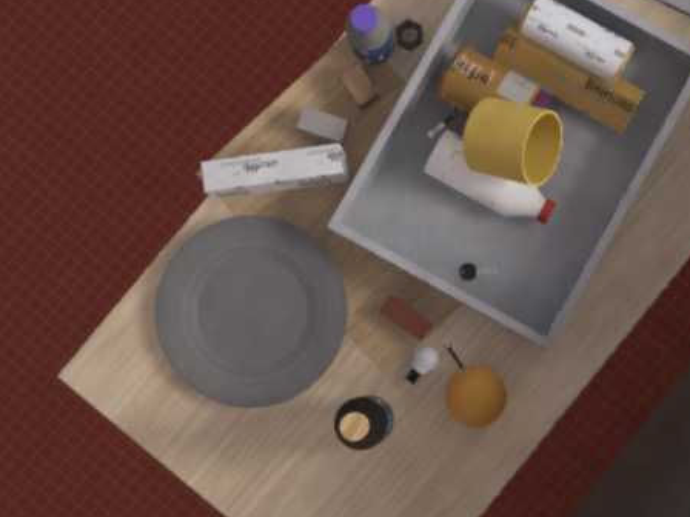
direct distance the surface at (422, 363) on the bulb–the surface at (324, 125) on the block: 1ft
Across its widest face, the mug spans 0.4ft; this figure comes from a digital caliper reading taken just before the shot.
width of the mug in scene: 0.4ft
